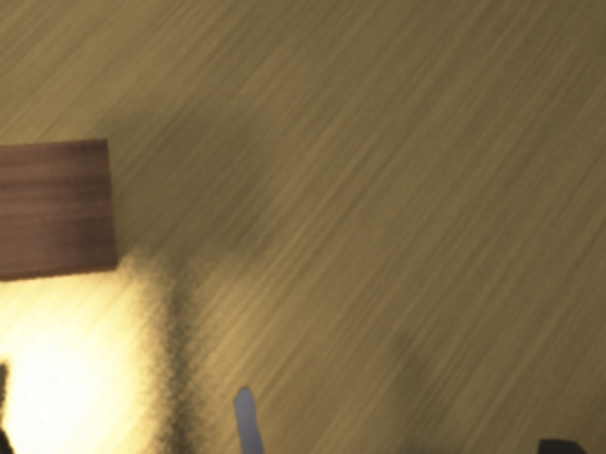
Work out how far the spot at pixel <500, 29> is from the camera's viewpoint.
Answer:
approx. 23.7 cm
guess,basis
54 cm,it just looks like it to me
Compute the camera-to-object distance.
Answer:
approx. 23.7 cm
